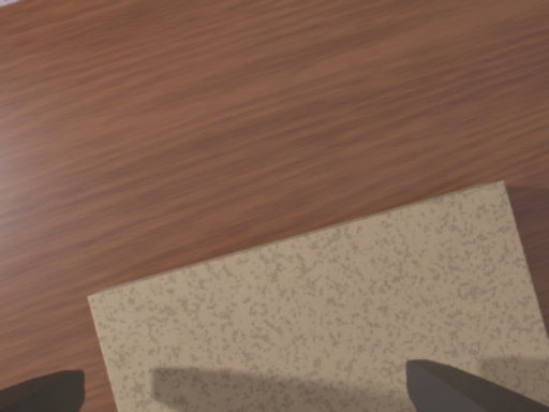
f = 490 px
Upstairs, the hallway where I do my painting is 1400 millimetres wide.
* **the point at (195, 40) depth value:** 210 millimetres
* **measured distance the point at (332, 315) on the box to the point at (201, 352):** 52 millimetres
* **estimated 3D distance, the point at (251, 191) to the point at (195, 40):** 70 millimetres
